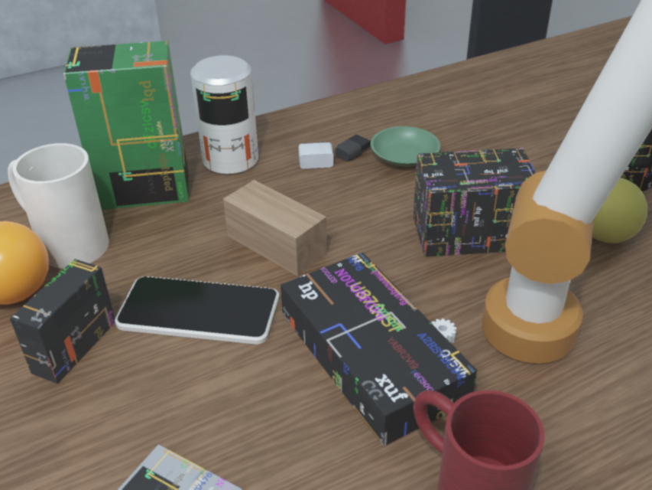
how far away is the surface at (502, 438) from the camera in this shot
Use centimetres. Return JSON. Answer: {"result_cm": 56.2}
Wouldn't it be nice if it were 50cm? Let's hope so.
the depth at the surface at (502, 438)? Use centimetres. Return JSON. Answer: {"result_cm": 56.2}
